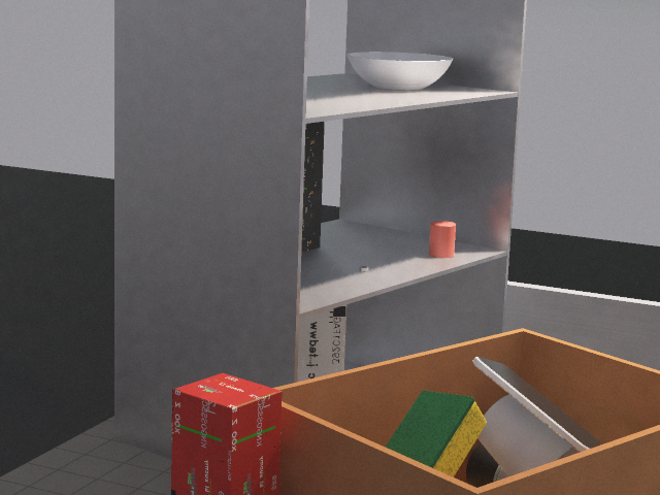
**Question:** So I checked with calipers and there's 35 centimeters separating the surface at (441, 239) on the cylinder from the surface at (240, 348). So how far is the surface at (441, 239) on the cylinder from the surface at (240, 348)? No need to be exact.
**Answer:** 35 centimeters

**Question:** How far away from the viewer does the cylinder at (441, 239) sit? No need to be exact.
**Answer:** approx. 168 centimeters

